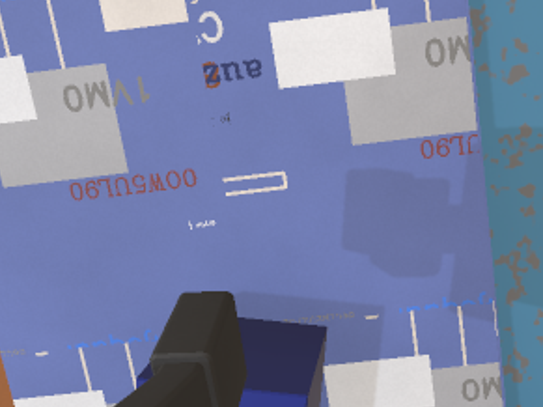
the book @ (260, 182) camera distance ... 16.9 centimeters
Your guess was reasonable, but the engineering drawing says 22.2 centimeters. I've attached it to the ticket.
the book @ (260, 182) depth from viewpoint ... 22.2 centimeters
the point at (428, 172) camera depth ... 20.9 centimeters
